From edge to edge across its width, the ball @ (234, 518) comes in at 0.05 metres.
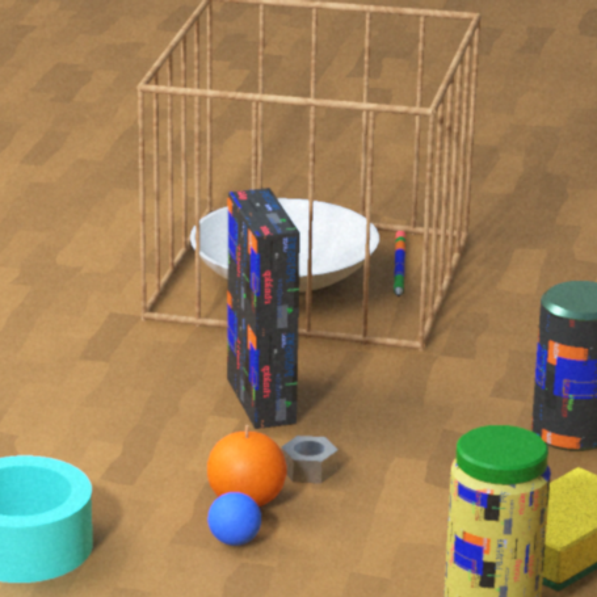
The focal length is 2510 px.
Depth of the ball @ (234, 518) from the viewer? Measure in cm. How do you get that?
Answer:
Real size ≈ 5.0 cm (given)
Endpoints: (209, 518), (260, 518)
Apparent size = 260 − 209 = 51 px
Distance = focal length × real size / apparent size = 2510 × 5.0 / 51 = 246.1 cm
